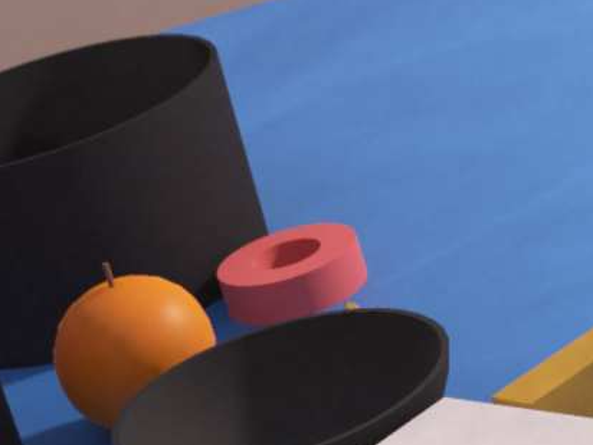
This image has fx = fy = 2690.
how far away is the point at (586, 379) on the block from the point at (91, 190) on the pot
294 mm
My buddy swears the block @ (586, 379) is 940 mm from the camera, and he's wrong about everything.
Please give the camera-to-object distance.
961 mm
